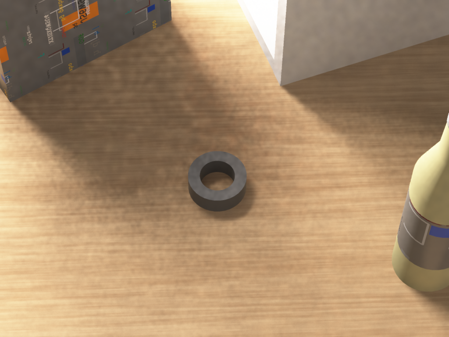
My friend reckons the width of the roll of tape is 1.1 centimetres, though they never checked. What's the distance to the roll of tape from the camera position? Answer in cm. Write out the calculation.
Real size ≈ 5.2 cm
Opposite edges: (188, 181), (246, 181)
Apparent size = 246 - 188 = 58 px
Focal length ≈ 1230 px
Depth = focal length * real size / apparent size = 1230 * 5.2 / 58 = 110.3 cm
